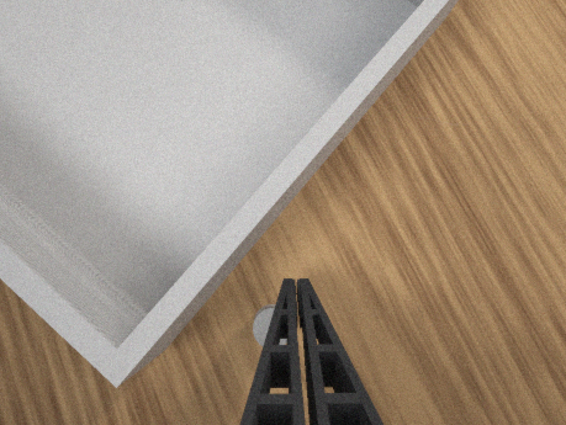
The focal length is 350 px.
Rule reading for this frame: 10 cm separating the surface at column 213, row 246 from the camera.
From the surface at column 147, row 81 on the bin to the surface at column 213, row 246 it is 9.6 cm.
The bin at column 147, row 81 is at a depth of 15.4 cm.
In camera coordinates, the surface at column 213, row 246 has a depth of 10 cm.
